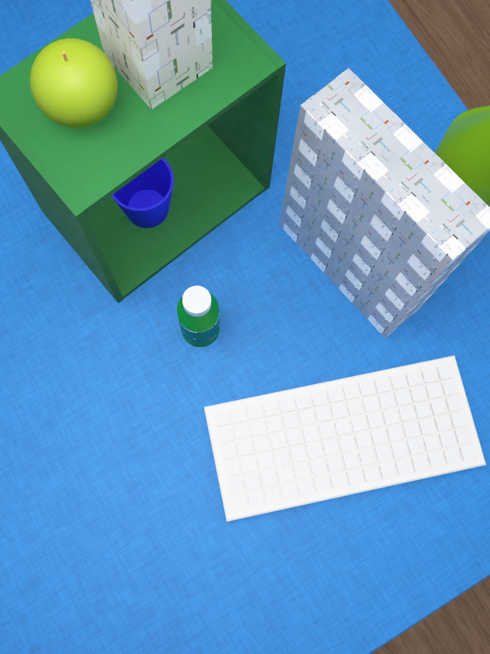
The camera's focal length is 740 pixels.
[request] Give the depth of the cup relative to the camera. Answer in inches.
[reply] 36.1 inches.
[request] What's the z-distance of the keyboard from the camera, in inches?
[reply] 33.2 inches.
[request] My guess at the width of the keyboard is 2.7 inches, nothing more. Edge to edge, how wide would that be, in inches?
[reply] 5.1 inches.
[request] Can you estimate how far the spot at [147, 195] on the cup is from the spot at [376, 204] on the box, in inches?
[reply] 13.7 inches.
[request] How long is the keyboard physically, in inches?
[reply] 11.8 inches.
